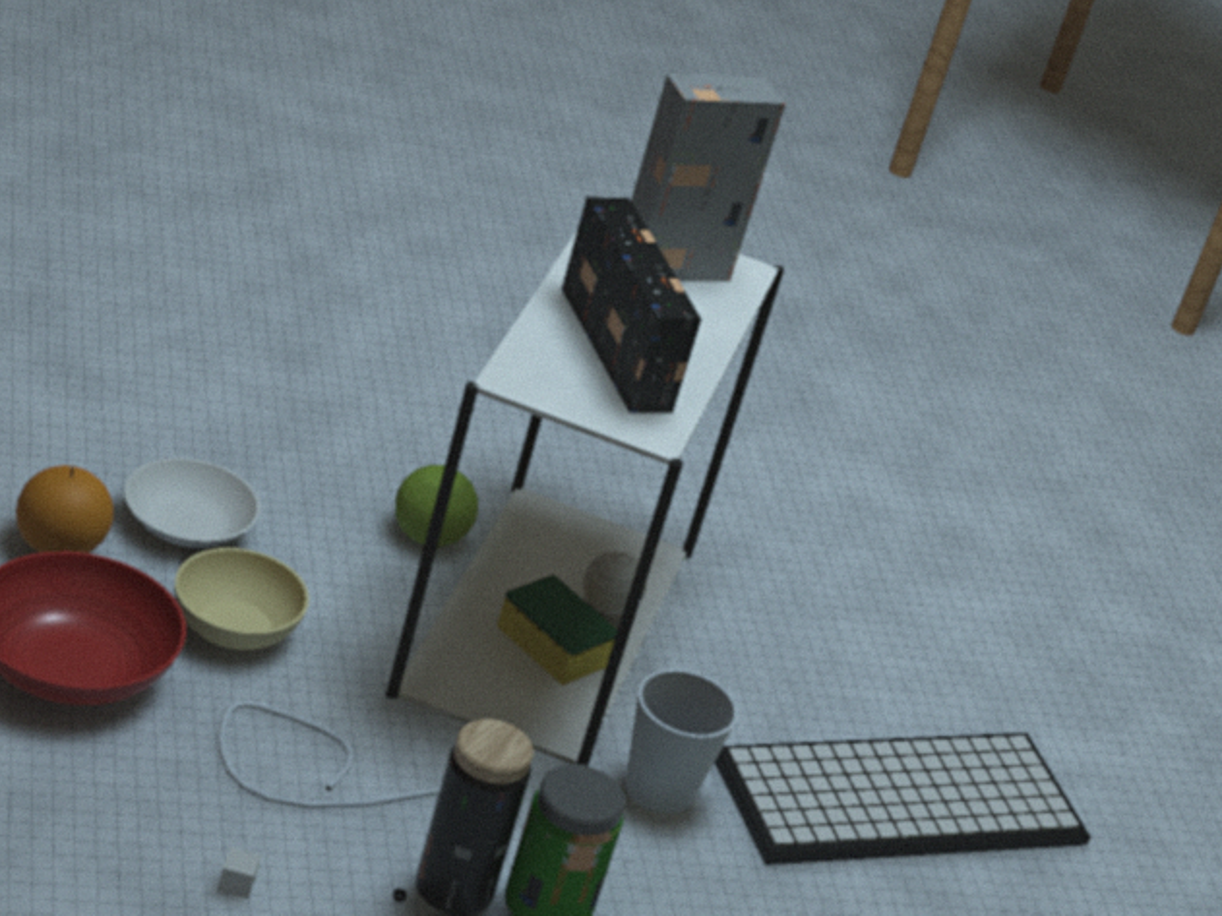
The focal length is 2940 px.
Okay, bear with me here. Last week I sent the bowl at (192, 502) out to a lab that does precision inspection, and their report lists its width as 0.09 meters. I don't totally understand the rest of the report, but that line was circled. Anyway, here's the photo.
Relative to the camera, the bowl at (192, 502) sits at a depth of 2 meters.
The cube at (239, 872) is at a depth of 1.7 meters.
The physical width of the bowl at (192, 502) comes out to 0.09 meters.
